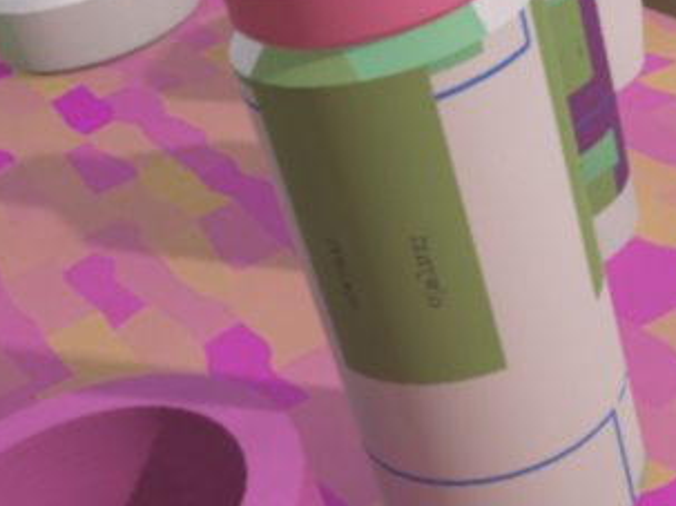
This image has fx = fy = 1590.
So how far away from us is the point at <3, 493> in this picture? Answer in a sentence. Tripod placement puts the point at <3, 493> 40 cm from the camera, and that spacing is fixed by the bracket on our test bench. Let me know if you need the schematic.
The scene depth at the point at <3, 493> is 40 cm.
